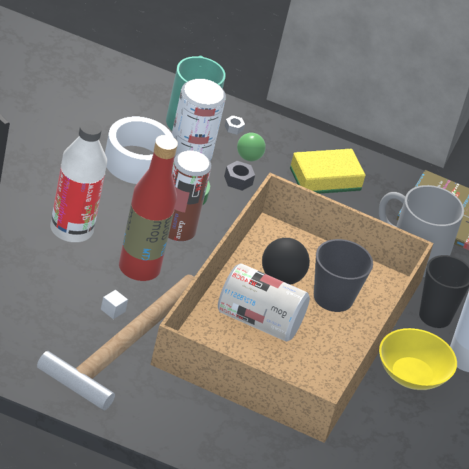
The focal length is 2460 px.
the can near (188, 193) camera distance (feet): 11.3
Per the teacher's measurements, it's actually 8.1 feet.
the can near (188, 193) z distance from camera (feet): 8.1
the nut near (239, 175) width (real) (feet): 0.1
